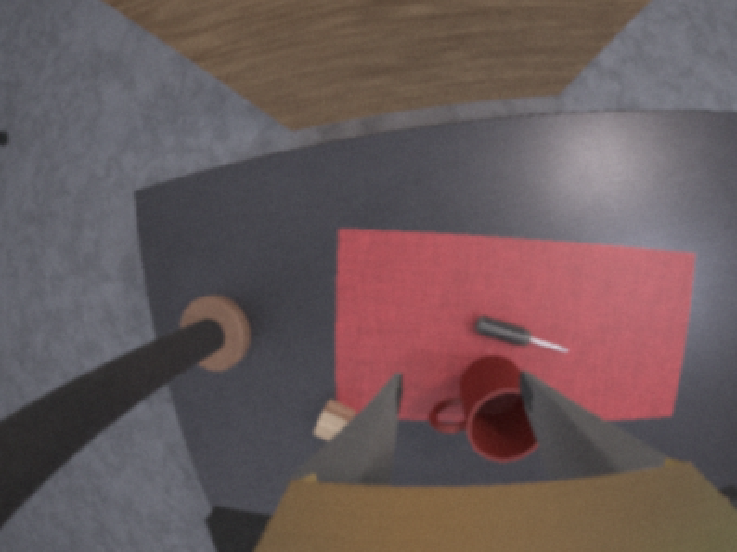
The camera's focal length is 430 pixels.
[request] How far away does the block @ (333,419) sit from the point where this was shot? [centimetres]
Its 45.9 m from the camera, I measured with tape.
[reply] About 45.9 cm, going by the photo. Is 45.9 m a typo?
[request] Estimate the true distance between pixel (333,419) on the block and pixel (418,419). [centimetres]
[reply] 10.1 cm
